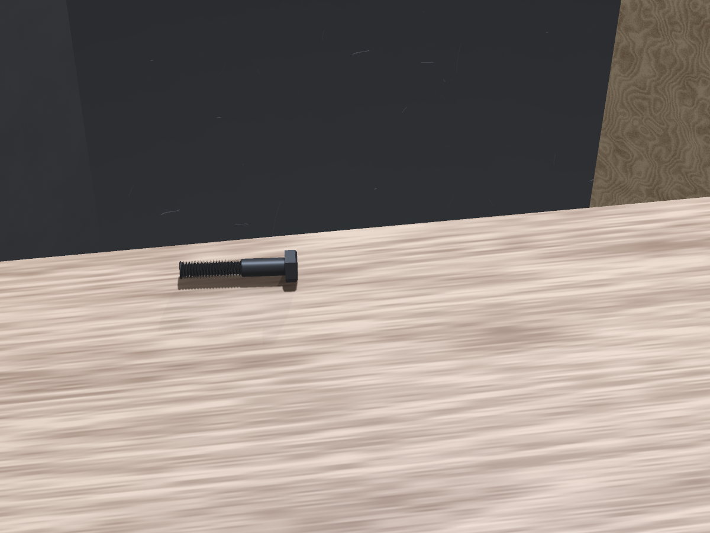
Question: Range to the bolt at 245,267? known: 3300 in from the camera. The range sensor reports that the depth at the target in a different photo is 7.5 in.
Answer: I think there's been a mix-up: it looks like 18.7 in, not 3300 in.

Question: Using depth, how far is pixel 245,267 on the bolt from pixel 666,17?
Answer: 26.1 in

